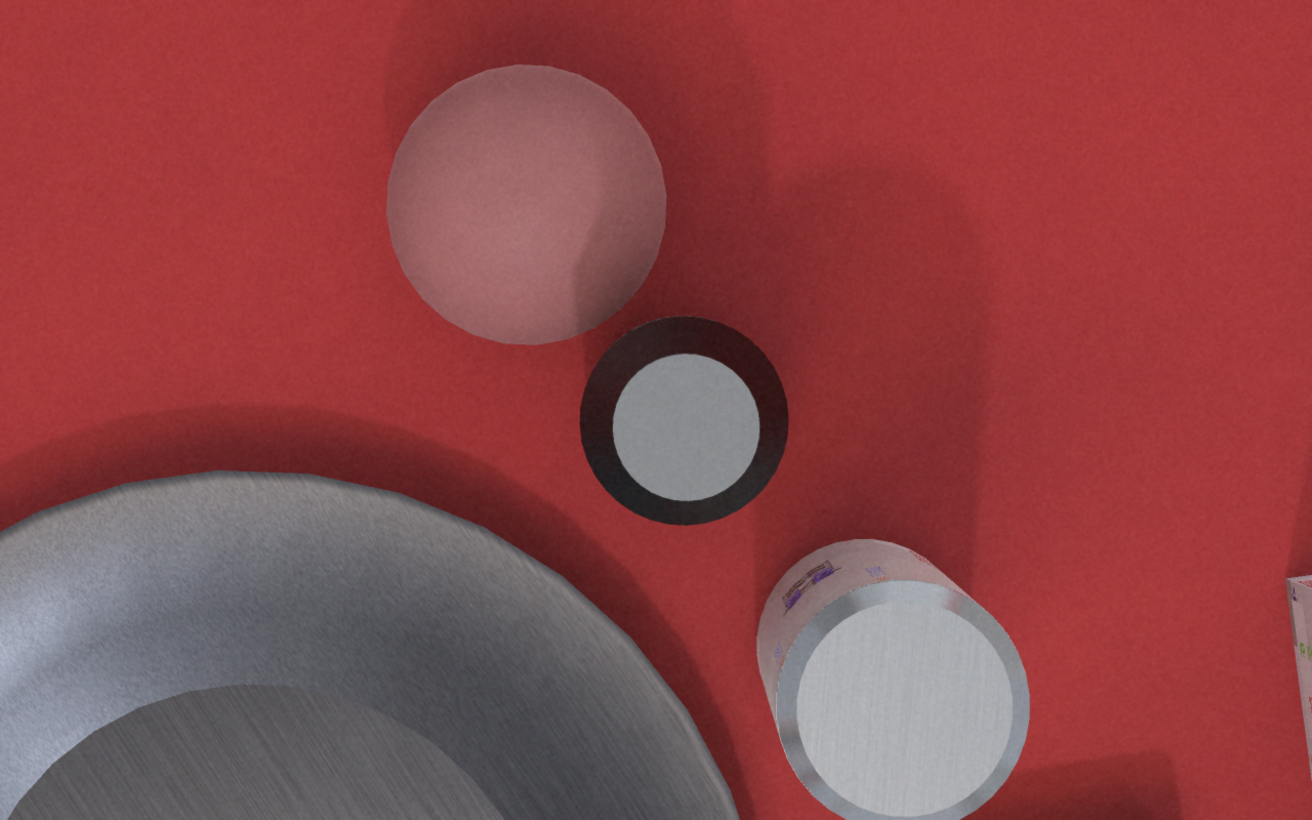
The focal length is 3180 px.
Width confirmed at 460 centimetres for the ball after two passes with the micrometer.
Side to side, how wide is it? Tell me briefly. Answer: I think there's been a mix-up: it looks like 6.5 centimetres, not 460 centimetres.
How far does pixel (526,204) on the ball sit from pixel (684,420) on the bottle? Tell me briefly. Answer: Estimated: 9.6 centimetres.
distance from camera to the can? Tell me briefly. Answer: Roughly 66.1 centimetres from the viewpoint.
